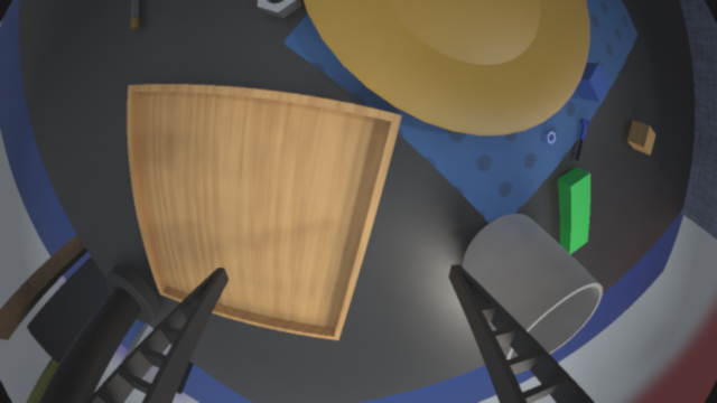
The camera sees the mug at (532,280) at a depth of 5 inches.
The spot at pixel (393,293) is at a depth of 8.7 inches.
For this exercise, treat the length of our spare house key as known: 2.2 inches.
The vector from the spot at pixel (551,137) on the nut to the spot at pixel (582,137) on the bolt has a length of 1.6 inches.
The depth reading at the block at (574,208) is 6.6 inches.
